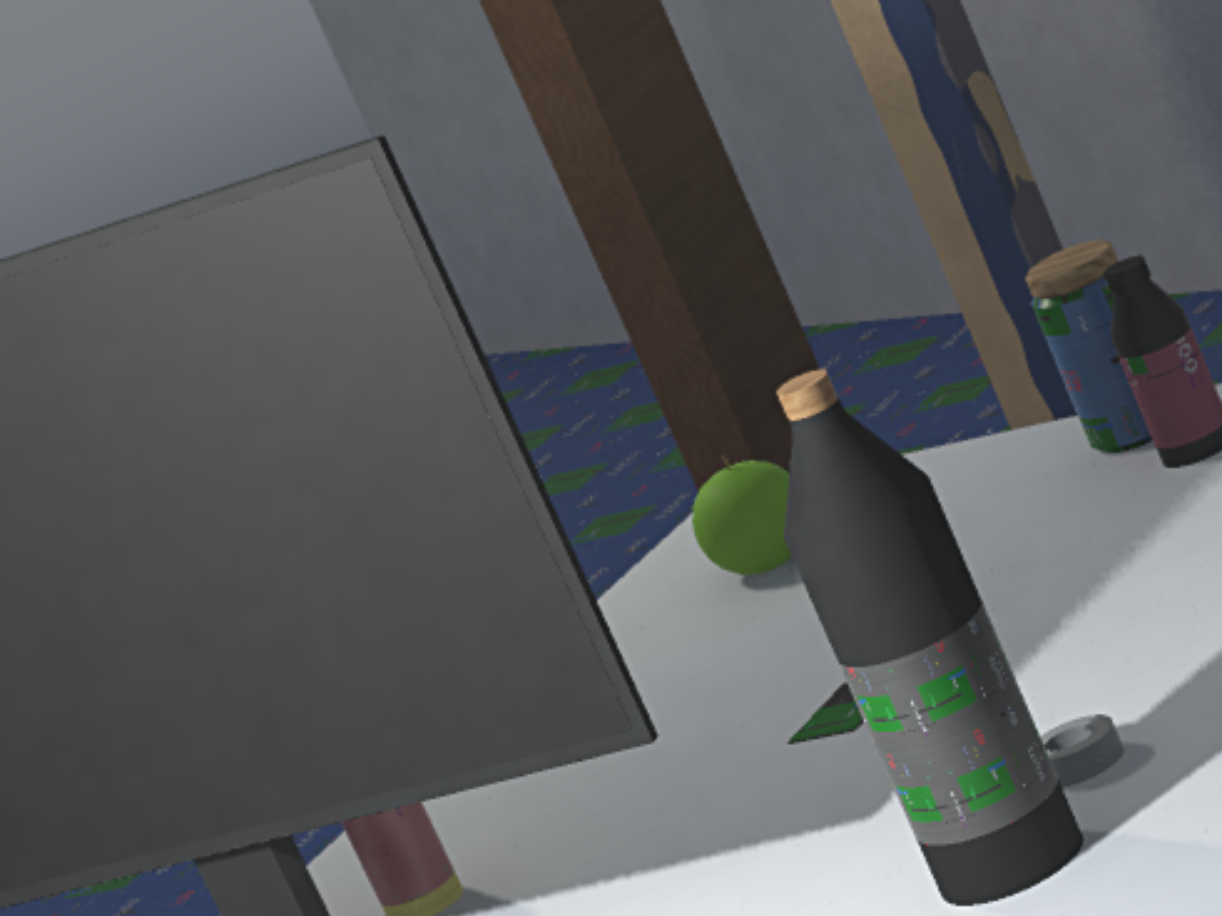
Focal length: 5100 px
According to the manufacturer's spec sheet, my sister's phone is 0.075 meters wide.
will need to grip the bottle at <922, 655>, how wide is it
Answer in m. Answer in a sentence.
The bottle at <922, 655> has a width of 0.09 meters.

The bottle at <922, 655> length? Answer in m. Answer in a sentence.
The true length of the bottle at <922, 655>, not its pixel size, is 0.32 meters.

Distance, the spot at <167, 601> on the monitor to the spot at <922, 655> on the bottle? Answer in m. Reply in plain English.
Straight-line distance, the spot at <167, 601> on the monitor to the spot at <922, 655> on the bottle: 0.48 meters.

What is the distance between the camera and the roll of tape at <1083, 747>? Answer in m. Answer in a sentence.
Relative to the camera, the roll of tape at <1083, 747> sits at a depth of 2.99 meters.

